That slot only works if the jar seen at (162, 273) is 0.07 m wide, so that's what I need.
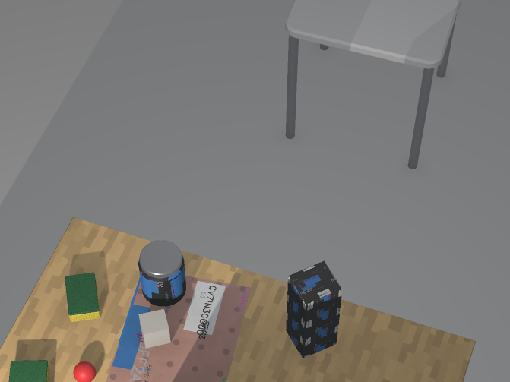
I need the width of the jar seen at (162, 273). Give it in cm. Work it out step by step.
Depth ≈ 240.3 cm
Edges: (140, 276), (184, 270)
Span in the image = √((184 - 140)² + (276 - 270)²) = 44 px
Focal length ≈ 1250 px
Real span = depth × span in the image / focal length = 240.3 × 44 / 1250 = 8.5 cm
